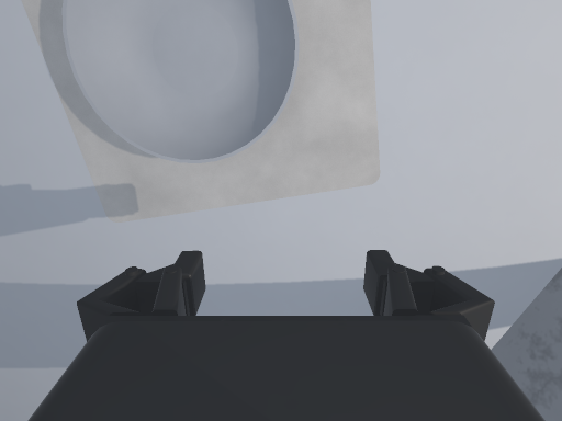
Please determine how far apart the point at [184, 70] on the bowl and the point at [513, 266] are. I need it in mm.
401 mm
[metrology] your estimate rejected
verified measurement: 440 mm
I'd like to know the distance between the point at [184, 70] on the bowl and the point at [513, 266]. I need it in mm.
440 mm
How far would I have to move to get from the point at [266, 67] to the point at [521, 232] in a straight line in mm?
347 mm
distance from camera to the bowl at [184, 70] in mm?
328 mm
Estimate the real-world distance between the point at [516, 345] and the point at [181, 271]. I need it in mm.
572 mm
